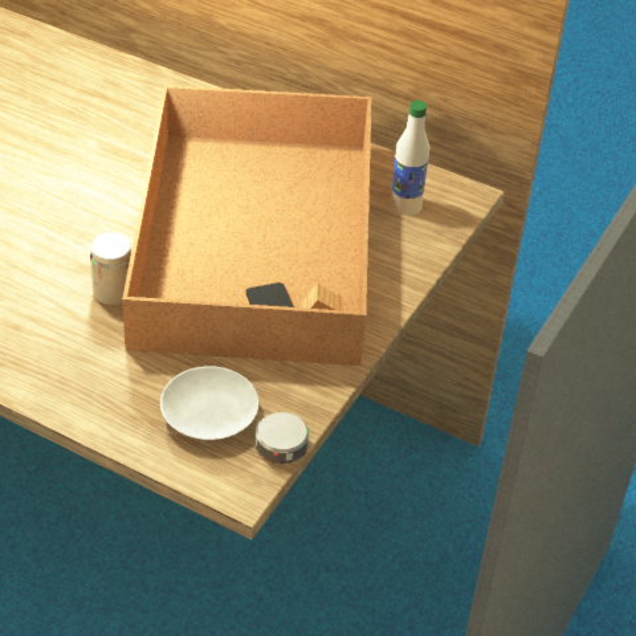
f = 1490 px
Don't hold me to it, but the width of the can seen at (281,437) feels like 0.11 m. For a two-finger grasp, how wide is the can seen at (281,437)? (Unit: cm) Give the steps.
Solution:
Depth ≈ 235.2 cm
Endpoints: (256, 437), (308, 437)
Size in the image = 308 - 256 = 52 px
Real size = depth × size in the image / focal length = 235.2 × 52 / 1490 = 8.2 cm
